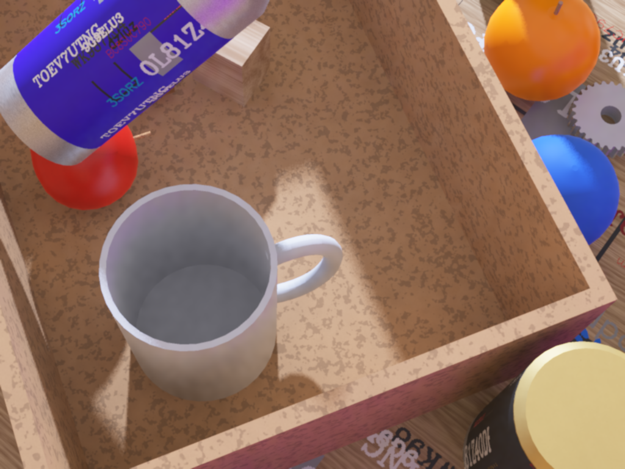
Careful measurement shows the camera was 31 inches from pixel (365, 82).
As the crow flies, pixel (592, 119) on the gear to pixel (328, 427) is 14 inches.
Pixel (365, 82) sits 31 inches from the camera.
